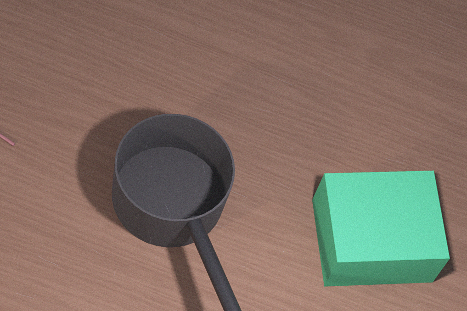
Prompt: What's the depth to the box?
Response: 1.98 metres

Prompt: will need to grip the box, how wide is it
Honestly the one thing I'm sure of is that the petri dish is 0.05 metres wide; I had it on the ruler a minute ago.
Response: 0.18 metres

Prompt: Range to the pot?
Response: 2.07 metres

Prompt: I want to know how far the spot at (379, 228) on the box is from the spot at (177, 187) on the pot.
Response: 0.3 metres

